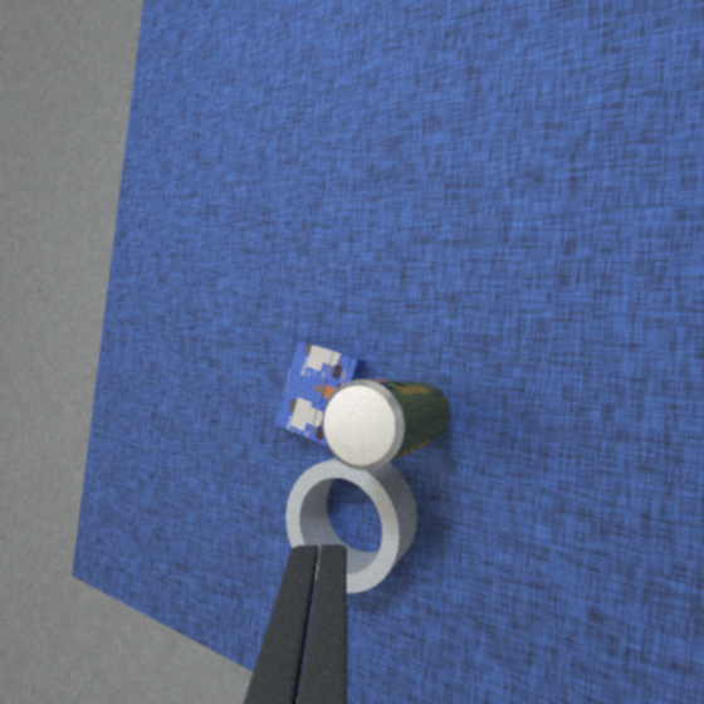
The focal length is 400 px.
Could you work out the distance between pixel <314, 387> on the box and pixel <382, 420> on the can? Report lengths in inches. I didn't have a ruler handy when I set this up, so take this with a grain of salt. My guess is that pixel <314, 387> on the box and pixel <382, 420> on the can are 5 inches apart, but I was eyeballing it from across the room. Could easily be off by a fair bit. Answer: It comes to 6.3 inches.
